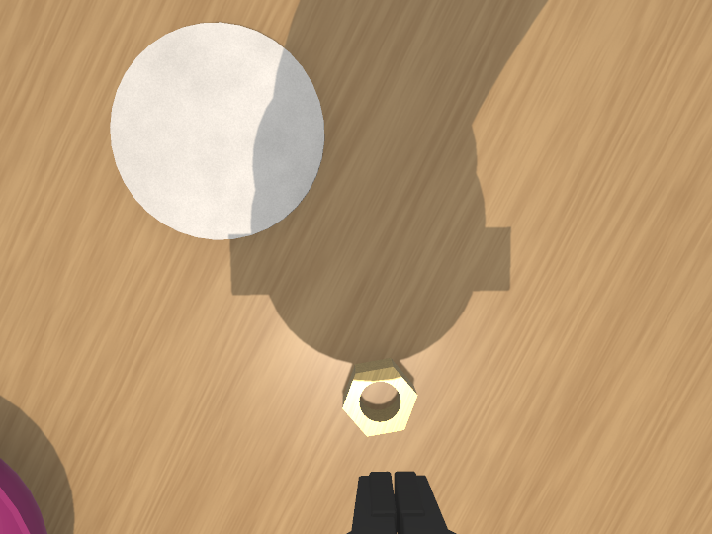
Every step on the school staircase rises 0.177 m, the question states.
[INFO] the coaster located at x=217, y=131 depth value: 0.278 m
